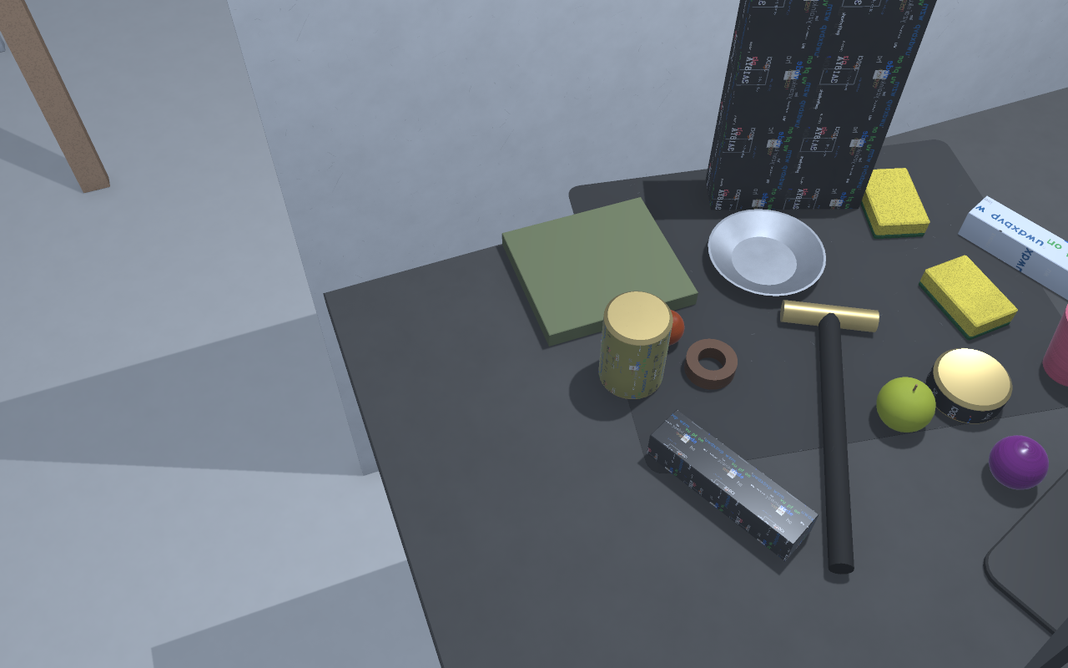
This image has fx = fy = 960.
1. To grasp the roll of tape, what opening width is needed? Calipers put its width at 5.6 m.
It looks closer to 5.6 centimeters, so I'd double-check that 5.6 m.
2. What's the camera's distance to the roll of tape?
Its depth is about 112 centimeters.
